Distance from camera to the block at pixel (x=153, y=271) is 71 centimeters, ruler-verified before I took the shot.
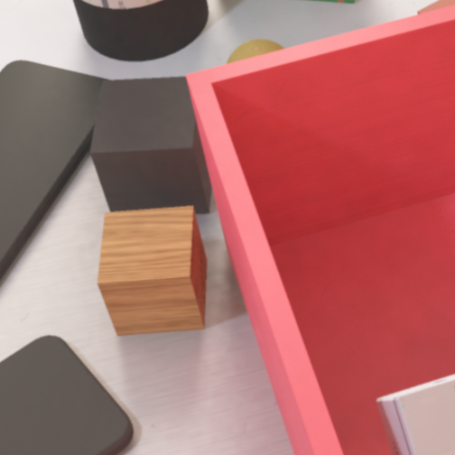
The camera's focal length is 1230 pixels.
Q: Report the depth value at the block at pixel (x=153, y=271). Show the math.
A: Distance = 71.0 cm (your figure)
So the depth is 71.0 cm.
